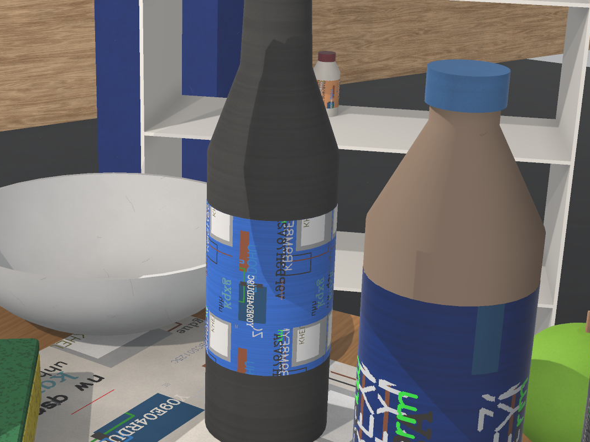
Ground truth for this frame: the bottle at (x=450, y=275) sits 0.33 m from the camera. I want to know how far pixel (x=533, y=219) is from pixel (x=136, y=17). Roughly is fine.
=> About 1.98 m.
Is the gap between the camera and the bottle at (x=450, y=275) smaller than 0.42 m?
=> Yes.
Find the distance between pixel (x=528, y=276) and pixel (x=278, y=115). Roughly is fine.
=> About 0.11 m.
